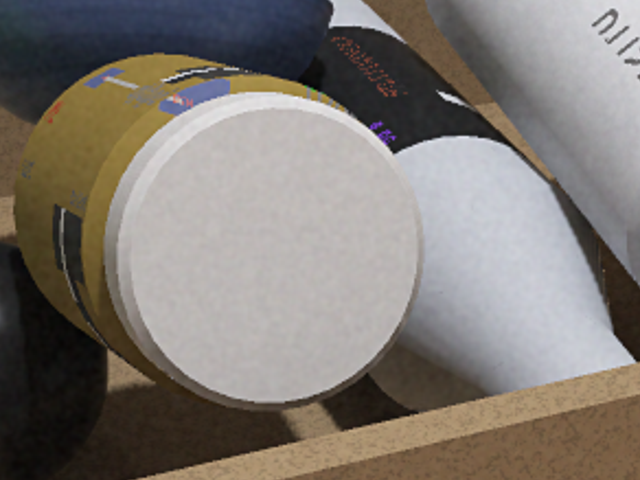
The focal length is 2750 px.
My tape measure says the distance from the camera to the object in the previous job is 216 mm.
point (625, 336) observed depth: 658 mm.
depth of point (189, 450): 623 mm.
